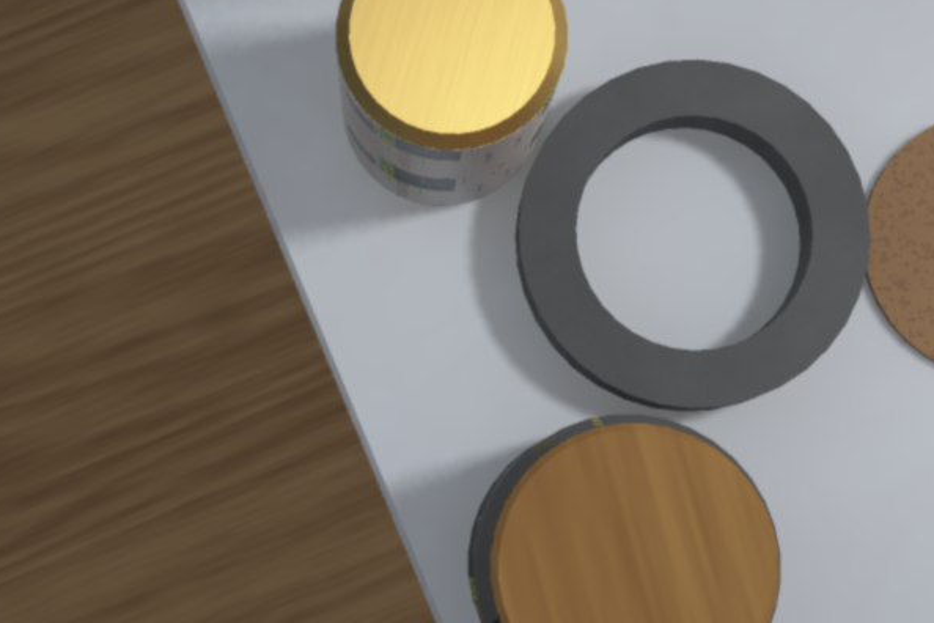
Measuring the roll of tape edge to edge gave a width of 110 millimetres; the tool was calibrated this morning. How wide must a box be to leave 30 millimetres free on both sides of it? 170 millimetres
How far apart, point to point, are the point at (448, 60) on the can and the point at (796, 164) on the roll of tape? 149 millimetres
